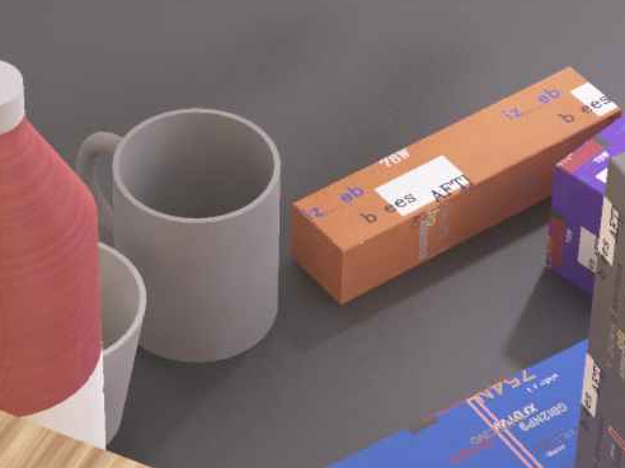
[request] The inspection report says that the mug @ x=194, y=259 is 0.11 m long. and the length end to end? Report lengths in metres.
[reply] From what you told me, 0.11 meters.
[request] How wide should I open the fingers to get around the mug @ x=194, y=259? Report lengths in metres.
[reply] 0.07 meters
